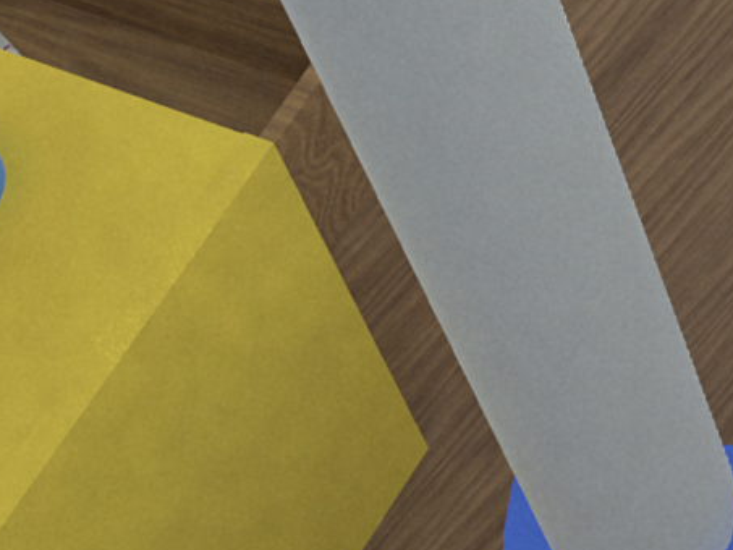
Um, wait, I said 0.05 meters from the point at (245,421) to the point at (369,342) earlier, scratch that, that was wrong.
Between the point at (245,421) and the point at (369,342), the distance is 0.08 meters.
